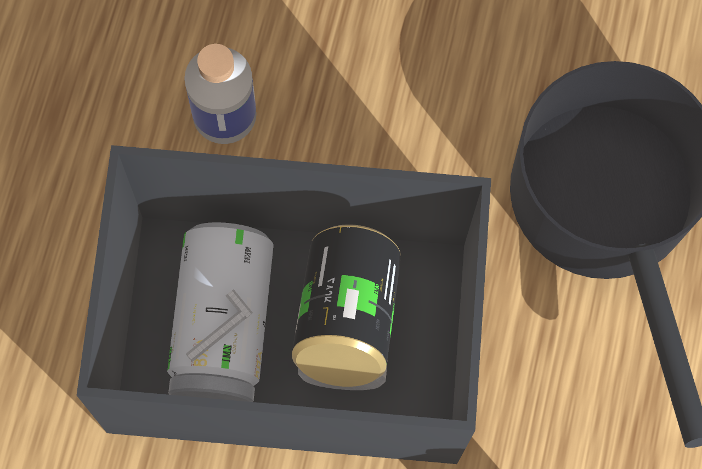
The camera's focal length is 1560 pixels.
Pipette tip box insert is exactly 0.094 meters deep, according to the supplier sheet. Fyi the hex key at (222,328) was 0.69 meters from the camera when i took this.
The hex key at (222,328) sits 0.69 meters from the camera.
